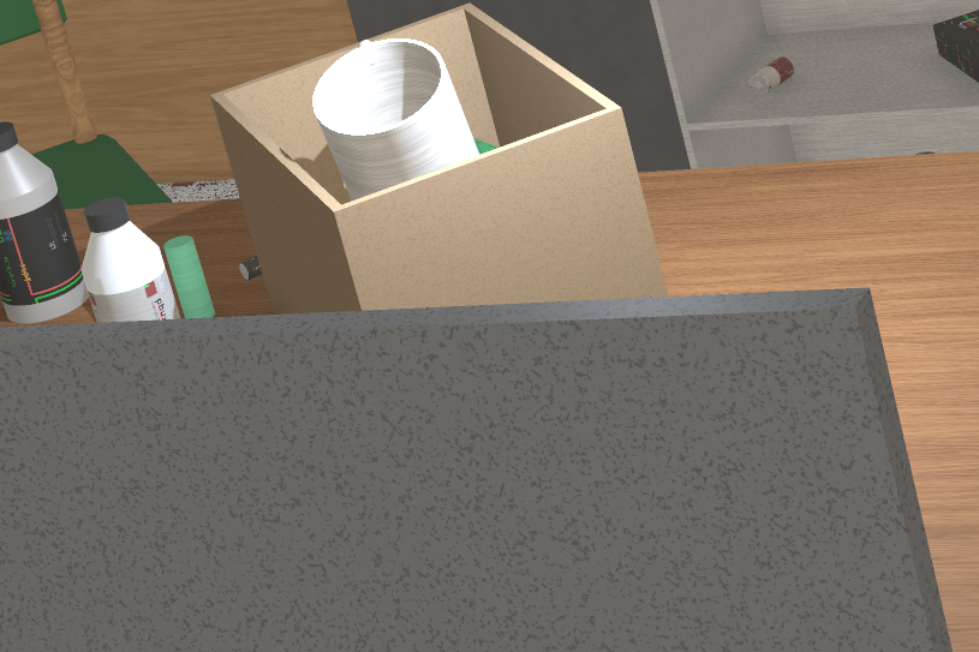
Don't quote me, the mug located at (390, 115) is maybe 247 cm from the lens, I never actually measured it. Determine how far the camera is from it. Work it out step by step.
Real size ~ 8.9 cm
Endpoints: (324, 134), (452, 85)
Size in the image = sqrt((452 - 324)**2 + (134 - 85)**2) = 137 px
Focal length ~ 3780 px
Distance from the camera = focal length * real size / size in the image = 3780 * 8.9 / 137 = 245.6 cm
